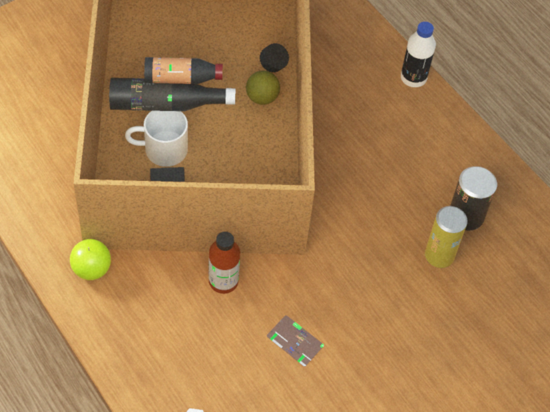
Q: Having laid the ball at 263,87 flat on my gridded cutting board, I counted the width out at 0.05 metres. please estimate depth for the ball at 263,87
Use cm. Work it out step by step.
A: True size ≈ 5.0 cm, as given
Endpoints: (246, 87), (279, 87)
Size in pixels = 279 − 246 = 33 px
Focal length ≈ 1210 px
Distance = focal length × true size / size in pixels = 1210 × 5.0 / 33 = 183.3 cm
